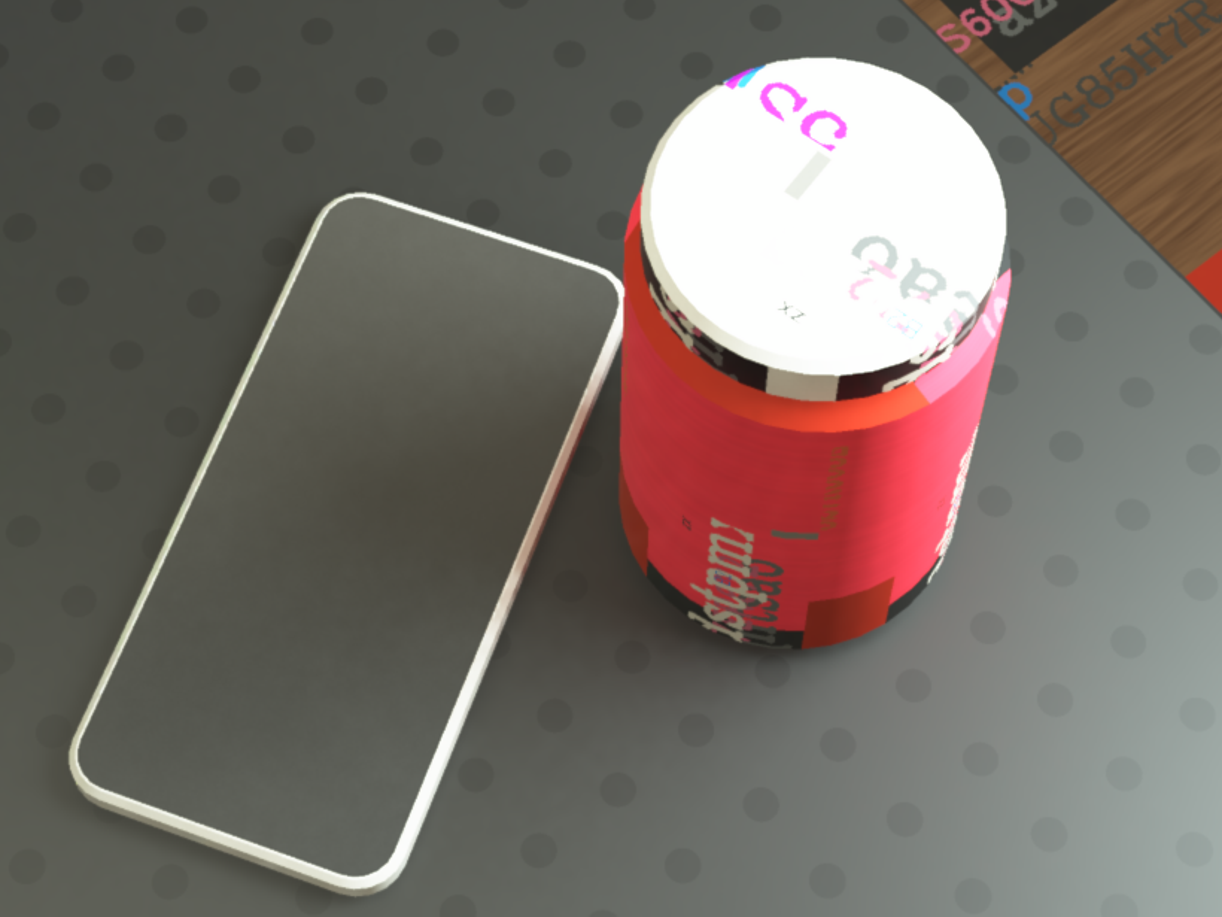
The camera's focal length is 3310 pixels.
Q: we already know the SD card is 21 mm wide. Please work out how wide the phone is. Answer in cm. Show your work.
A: Distance ≈ 73.2 cm
Endpoints: (198, 474), (512, 603)
Apparent size = √((512 - 198)² + (603 - 474)²) = 339 px
True size = distance × apparent size / focal length = 73.2 × 339 / 3310 = 7.5 cm
